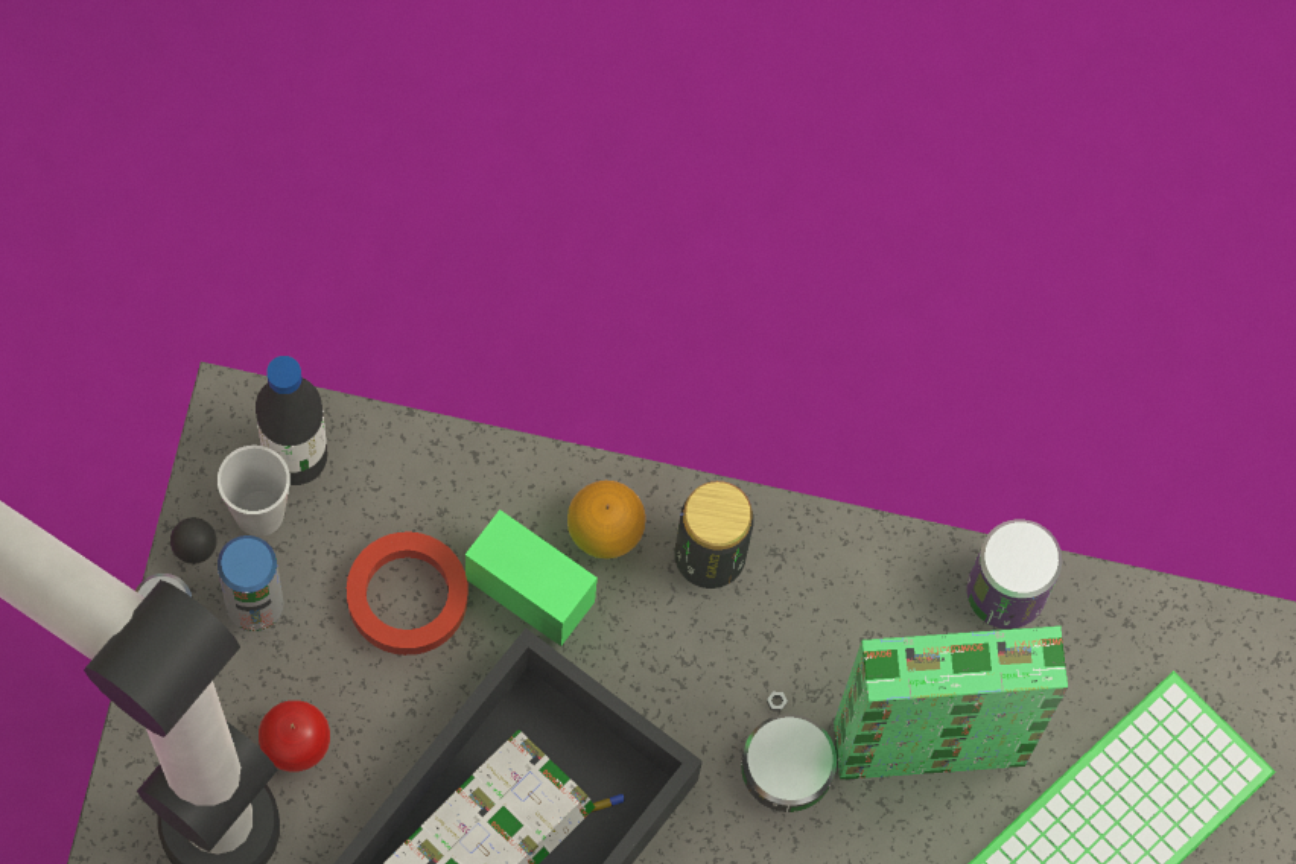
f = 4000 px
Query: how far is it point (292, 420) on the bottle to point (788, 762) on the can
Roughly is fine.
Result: ~2 ft
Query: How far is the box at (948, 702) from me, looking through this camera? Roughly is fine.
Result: 11 ft.
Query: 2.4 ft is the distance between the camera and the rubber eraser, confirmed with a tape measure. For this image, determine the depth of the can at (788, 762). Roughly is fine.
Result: Maybe 12 ft.
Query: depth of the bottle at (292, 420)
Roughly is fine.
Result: Estimated at 12 ft.
